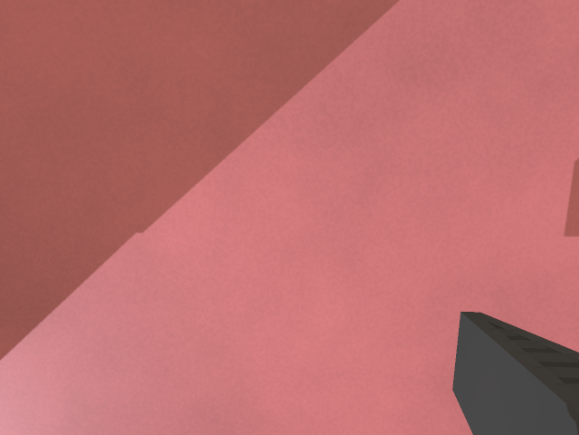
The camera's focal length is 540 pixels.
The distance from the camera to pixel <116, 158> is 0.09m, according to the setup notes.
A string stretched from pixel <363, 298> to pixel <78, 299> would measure 0.05m.
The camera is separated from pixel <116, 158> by 0.09m.
